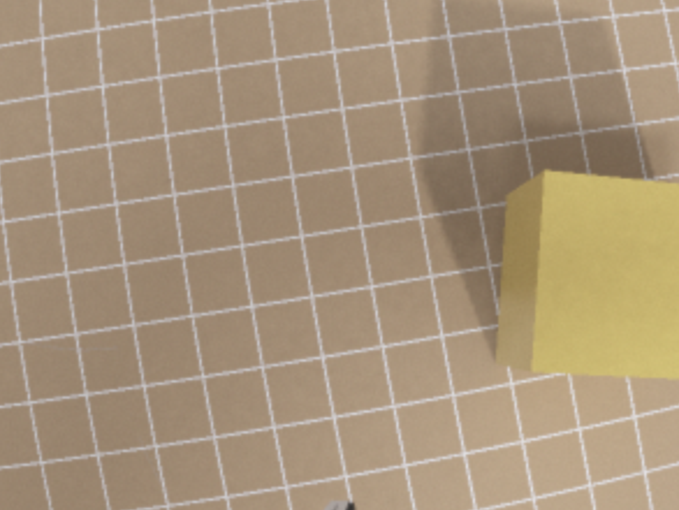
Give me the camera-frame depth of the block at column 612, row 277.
27.2 cm
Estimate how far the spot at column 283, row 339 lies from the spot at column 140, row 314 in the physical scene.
4.7 cm
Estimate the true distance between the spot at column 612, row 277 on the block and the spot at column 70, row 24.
19.3 cm
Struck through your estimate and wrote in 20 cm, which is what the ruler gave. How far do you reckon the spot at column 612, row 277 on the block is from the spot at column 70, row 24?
20 cm
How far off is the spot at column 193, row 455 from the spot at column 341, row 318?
6.7 cm
